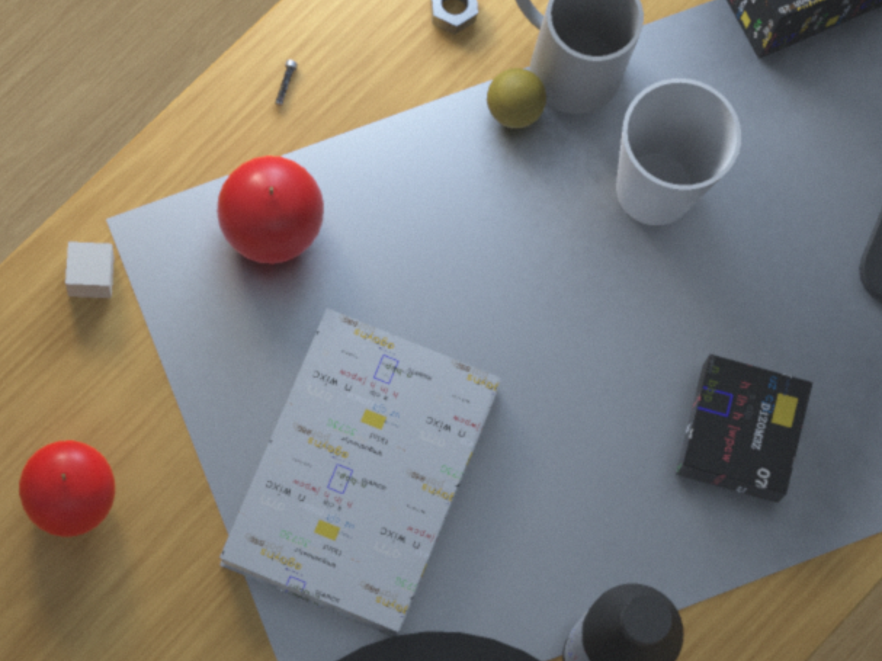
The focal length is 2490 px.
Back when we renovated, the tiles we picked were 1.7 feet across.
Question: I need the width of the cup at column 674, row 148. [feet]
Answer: roughly 0.3 feet

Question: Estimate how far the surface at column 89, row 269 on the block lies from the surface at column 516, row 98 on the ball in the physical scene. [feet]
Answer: roughly 1.1 feet

